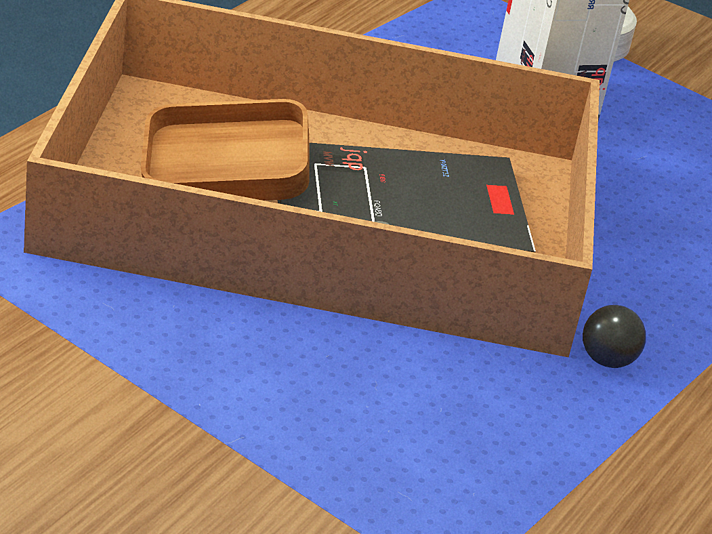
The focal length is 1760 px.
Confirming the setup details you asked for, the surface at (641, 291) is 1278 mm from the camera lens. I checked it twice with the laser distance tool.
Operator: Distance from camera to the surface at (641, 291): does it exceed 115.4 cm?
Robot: Yes.
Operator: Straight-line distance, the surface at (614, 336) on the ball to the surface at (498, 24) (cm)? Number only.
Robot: 49.4
